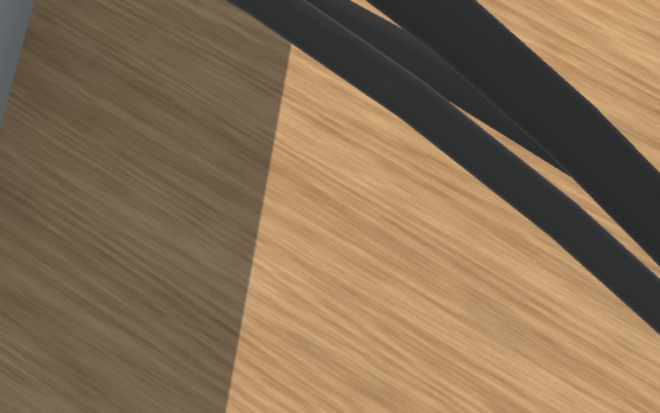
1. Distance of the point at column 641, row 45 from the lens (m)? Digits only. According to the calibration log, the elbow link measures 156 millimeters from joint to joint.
0.842
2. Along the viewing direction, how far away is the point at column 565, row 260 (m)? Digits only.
0.782
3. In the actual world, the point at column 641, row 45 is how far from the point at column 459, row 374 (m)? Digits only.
0.128
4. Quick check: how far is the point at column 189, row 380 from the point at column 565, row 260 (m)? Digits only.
0.095
